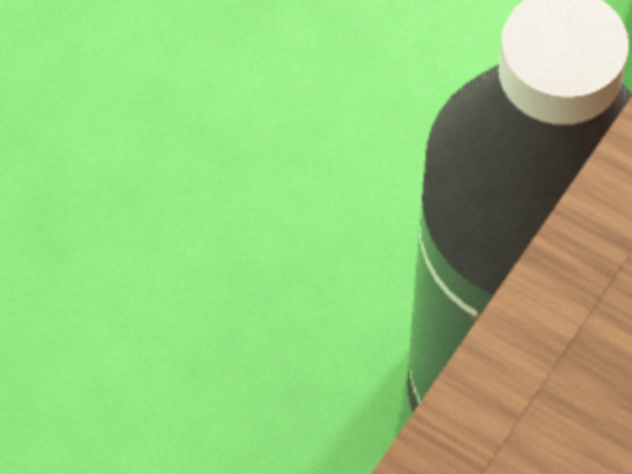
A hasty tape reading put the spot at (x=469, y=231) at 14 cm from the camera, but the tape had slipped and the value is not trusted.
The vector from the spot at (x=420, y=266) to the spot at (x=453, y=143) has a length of 6 cm.
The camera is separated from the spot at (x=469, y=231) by 71.9 cm.
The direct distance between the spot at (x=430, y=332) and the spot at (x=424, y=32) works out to 15.3 cm.
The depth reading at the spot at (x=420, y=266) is 76.9 cm.
